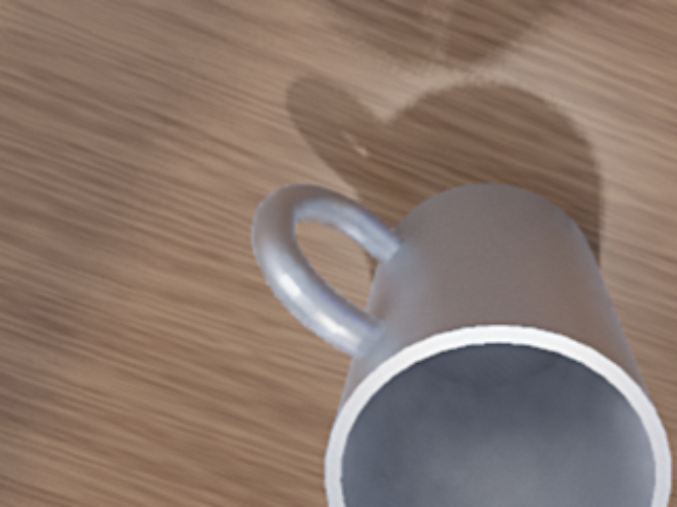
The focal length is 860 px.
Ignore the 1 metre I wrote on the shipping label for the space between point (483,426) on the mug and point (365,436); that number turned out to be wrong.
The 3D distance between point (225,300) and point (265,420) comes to 0.04 metres.
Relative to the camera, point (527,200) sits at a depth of 0.24 metres.
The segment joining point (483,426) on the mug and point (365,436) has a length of 0.06 metres.
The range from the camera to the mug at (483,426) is 0.25 metres.
